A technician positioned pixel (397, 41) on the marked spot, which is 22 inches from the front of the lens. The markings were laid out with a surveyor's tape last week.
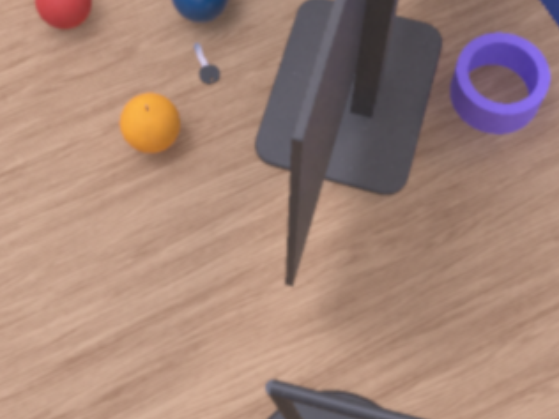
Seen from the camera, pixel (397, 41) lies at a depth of 22 inches.
